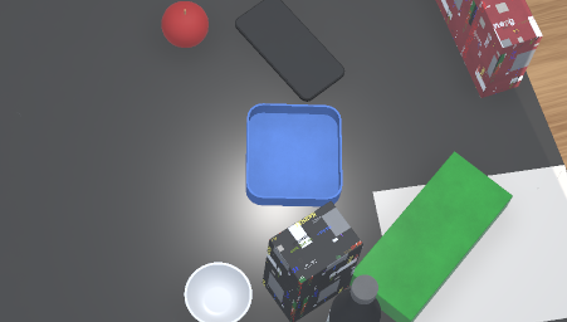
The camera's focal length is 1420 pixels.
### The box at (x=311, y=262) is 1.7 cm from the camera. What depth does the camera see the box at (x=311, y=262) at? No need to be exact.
Roughly 1.7 m. The 1.7 cm figure must have the wrong number or unit.

